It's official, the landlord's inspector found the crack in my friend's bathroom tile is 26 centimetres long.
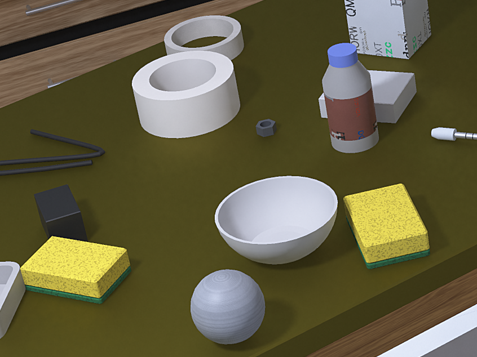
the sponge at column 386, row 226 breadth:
7 centimetres
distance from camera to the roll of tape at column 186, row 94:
182 centimetres
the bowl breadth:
12 centimetres
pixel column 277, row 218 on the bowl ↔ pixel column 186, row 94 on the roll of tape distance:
24 centimetres
